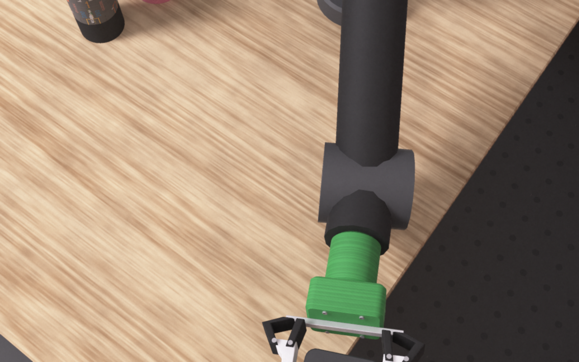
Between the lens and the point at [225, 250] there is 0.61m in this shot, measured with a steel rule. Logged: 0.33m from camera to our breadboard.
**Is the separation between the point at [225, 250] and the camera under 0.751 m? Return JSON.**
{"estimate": true}

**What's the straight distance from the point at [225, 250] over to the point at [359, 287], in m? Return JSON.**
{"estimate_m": 0.164}

